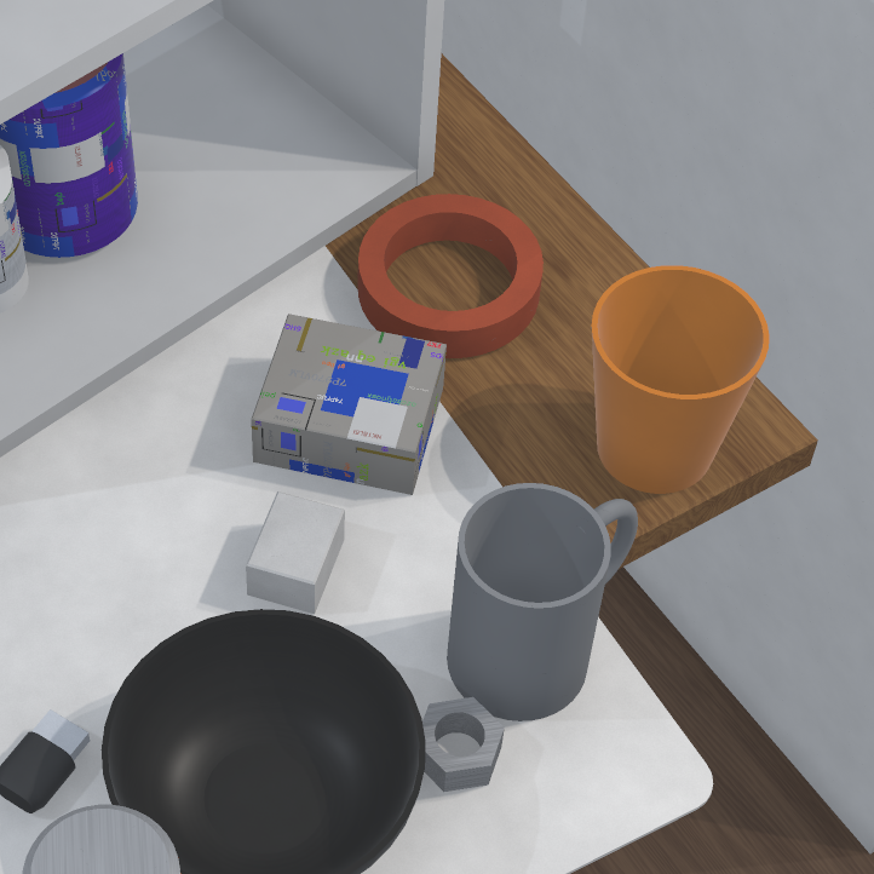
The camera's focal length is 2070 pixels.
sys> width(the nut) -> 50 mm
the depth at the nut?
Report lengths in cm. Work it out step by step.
Actual size = 5.0 cm (as stated)
Edges: (427, 745), (502, 743)
Apparent size = sqrt((502 - 427)^2 + (745 - 743)^2) = 75 px
Distance from the camera = focal length * actual size / apparent size = 2070 * 5.0 / 75 = 138.0 cm
